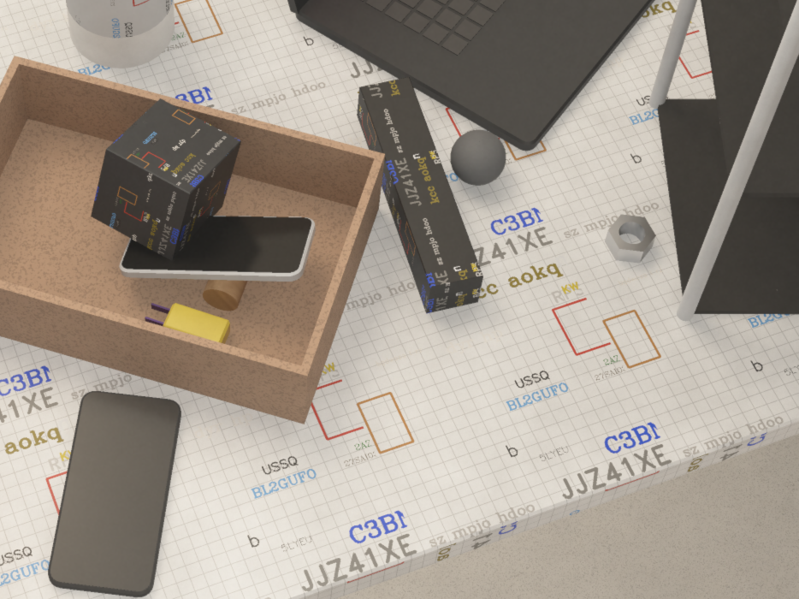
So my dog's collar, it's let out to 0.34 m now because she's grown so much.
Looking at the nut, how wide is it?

Around 0.03 m.

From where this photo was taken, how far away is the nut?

Around 1.5 m.

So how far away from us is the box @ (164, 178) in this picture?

Around 1.4 m.

